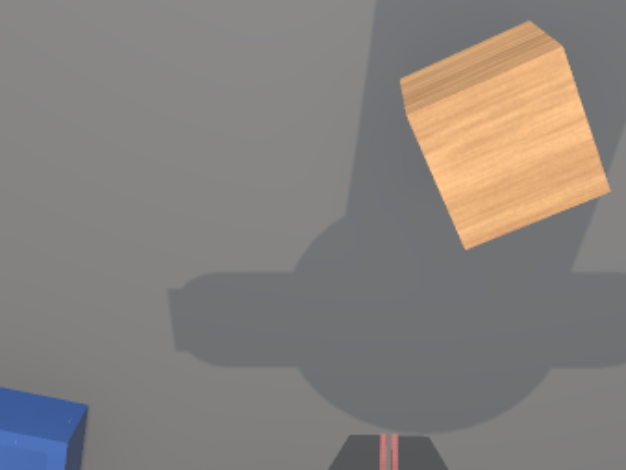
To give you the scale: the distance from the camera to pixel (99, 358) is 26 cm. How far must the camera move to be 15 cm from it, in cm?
11 cm
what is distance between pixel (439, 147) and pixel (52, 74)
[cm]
~11 cm
